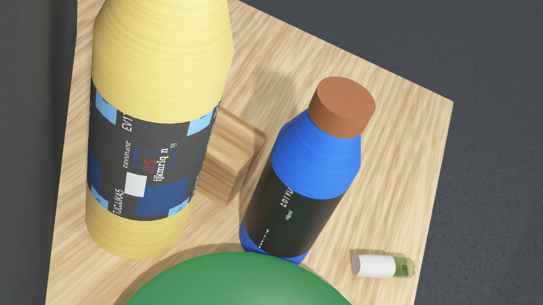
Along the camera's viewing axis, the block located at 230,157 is 326 millimeters out.
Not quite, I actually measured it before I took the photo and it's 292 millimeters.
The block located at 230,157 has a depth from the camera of 292 millimeters.
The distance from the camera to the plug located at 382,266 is 304 millimeters.
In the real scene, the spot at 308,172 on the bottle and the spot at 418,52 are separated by 1691 millimeters, point to point.
